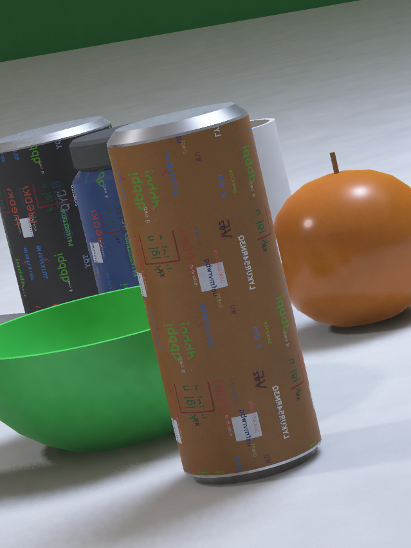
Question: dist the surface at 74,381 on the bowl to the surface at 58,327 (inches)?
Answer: around 4.5 inches

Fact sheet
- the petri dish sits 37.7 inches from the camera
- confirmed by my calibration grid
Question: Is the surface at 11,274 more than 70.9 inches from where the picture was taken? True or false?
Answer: false

